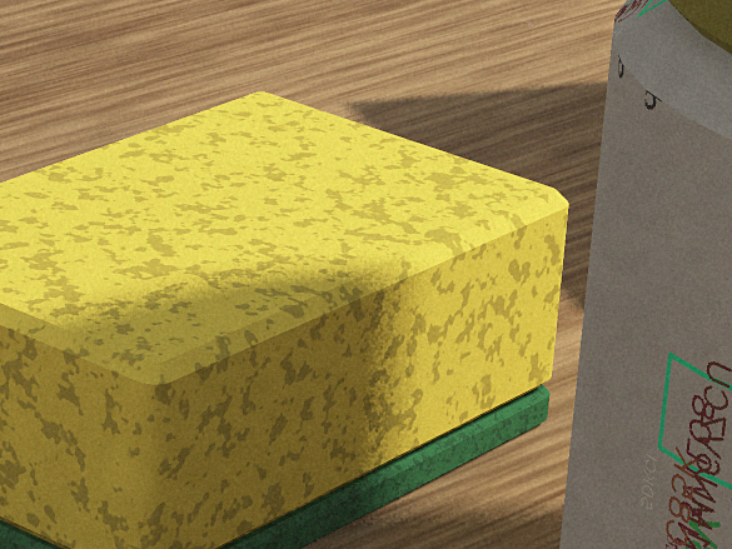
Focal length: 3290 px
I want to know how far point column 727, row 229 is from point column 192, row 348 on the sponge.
Estimated: 140 mm.
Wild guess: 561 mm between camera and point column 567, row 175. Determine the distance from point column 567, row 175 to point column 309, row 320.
Roughly 168 mm.
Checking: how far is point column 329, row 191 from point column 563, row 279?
Around 86 mm.
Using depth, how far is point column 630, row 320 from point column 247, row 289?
About 137 mm apart.
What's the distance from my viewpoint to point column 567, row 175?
The camera is 608 mm from point column 567, row 175.
